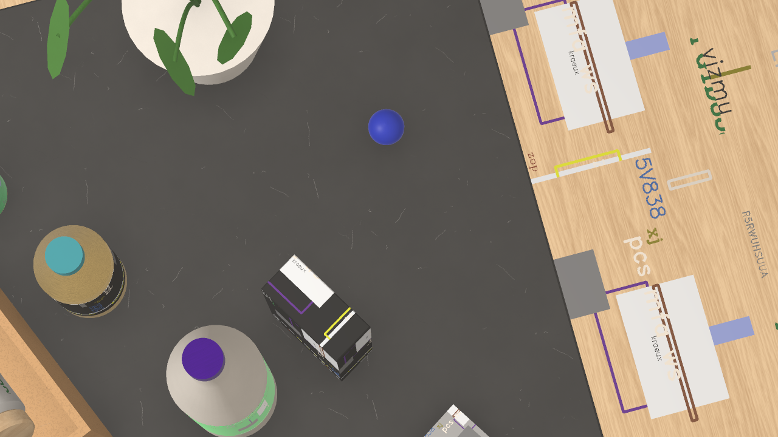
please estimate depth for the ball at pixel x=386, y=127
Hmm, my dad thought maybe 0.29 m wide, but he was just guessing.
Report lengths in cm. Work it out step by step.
True size ~ 3.0 cm
Opposite edges: (368, 127), (403, 127)
Size in pixels = 403 - 368 = 35 px
Focal length ~ 2190 px
Depth = focal length * true size / size in pixels = 2190 * 3.0 / 35 = 187.7 cm
